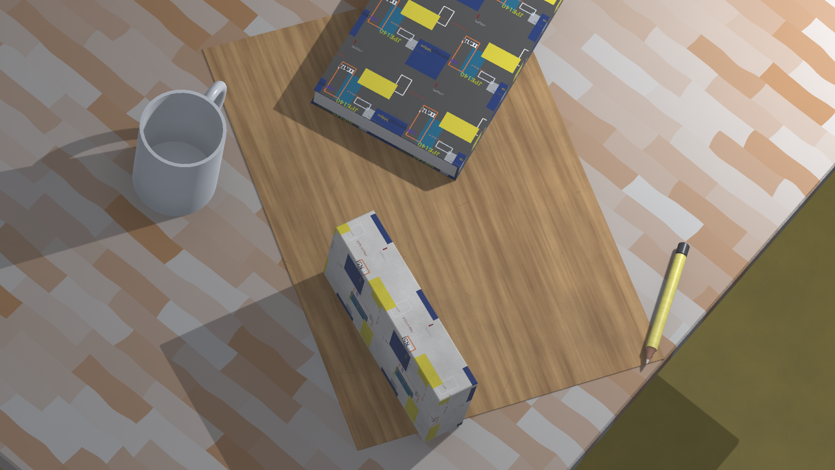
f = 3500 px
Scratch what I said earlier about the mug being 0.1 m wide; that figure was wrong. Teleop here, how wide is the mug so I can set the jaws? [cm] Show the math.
Distance from the camera ≈ 292.1 cm
Endpoints: (138, 139), (222, 152)
Size in pixels = √((222 - 138)² + (152 - 139)²) = 85 px
True size = distance from the camera × size in pixels / focal length = 292.1 × 85 / 3500 = 7.1 cm
